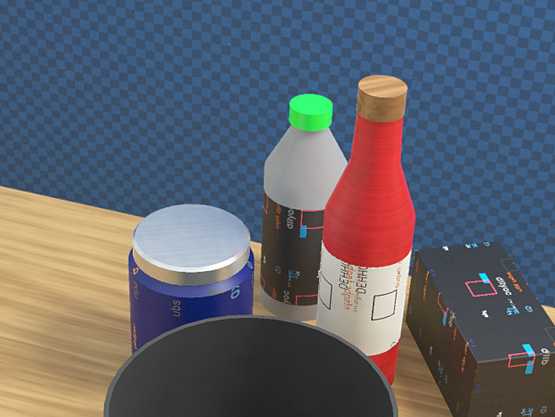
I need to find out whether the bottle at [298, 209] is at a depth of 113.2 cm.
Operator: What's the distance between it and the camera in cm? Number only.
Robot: 83.3
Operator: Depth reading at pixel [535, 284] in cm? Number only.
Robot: 131.8
